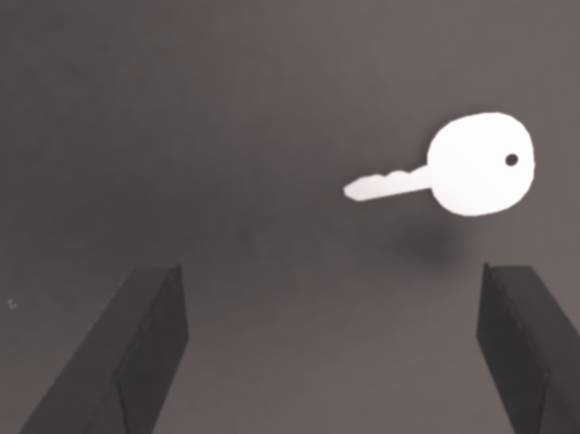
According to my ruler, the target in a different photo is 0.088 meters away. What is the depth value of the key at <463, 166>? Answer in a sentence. I'd say 0.142 meters.
